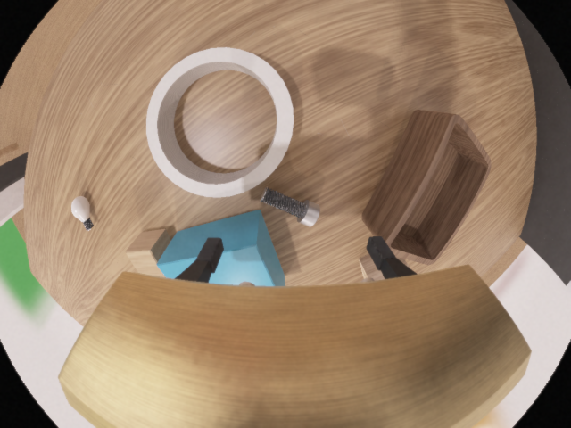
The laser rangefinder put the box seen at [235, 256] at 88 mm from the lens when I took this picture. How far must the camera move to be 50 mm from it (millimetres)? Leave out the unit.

38

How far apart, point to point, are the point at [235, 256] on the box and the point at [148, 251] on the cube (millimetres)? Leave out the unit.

62

